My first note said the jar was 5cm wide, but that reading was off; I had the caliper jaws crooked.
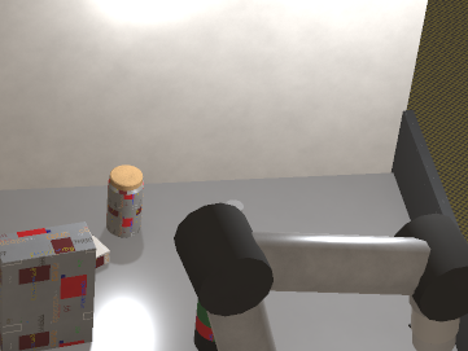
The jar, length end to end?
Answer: About 13cm
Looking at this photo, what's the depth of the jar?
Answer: About 314cm
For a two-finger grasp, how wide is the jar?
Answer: About 6cm
